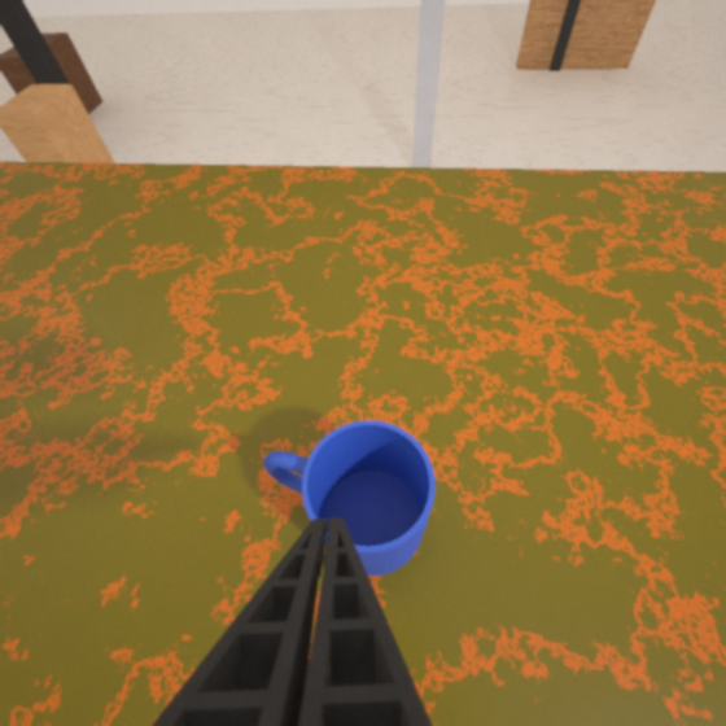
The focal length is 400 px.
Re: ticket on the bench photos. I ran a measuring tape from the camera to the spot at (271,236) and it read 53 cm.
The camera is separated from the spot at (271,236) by 53 cm.
